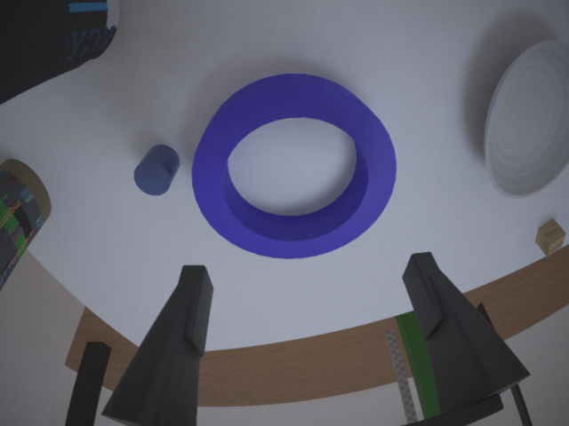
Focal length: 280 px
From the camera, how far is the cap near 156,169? 5.3 in
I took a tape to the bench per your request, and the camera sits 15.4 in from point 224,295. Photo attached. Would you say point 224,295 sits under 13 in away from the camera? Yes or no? no
